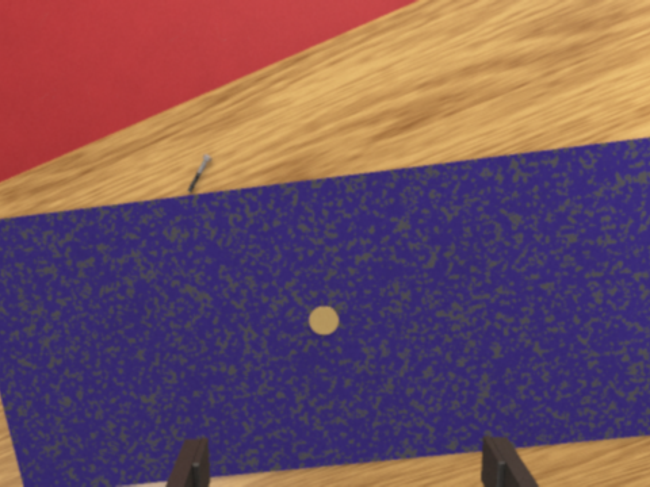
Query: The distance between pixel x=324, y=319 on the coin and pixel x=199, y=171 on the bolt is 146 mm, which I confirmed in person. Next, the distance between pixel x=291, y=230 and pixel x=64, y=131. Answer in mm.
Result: 792 mm.
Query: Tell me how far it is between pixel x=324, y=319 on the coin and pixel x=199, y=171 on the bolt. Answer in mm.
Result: 146 mm.
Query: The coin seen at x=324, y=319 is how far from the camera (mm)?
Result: 418 mm.
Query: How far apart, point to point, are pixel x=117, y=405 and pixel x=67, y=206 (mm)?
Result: 164 mm.
